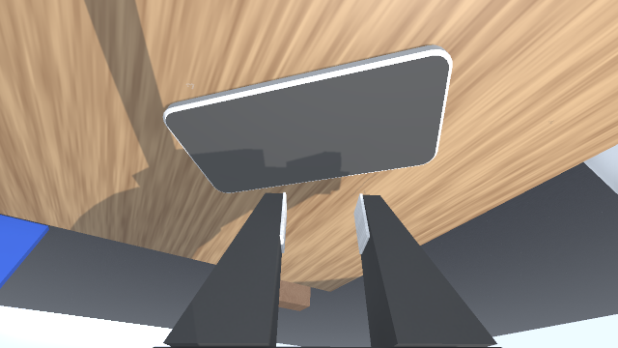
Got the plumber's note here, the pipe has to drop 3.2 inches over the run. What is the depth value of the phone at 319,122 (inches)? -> It's 5.4 inches away.
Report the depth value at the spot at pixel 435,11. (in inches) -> It's 4.1 inches away.
